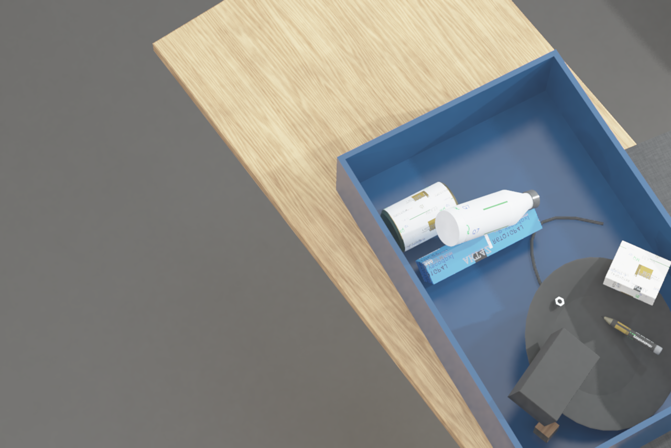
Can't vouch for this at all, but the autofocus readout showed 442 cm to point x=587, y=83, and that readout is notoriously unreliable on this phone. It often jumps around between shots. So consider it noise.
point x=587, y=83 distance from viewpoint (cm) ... 403
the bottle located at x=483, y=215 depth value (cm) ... 284
